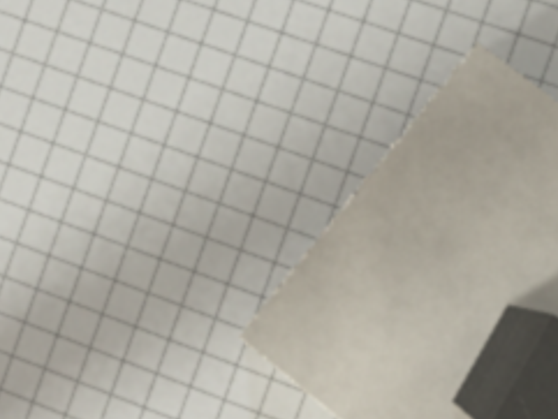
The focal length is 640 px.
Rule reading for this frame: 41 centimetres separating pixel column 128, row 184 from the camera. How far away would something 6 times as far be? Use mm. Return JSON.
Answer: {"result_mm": 2460}
